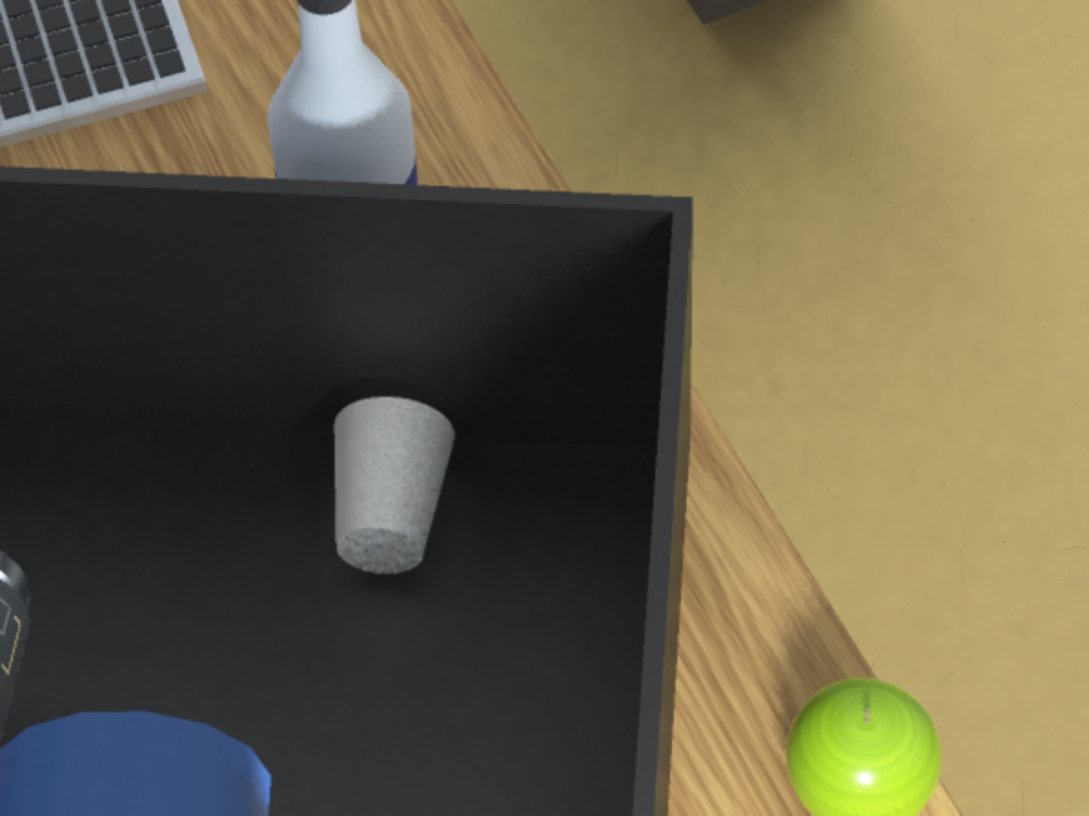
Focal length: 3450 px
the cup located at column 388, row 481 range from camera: 1.82 meters
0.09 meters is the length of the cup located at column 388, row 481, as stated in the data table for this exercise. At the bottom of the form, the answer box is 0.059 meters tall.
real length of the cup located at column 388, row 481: 0.09 meters
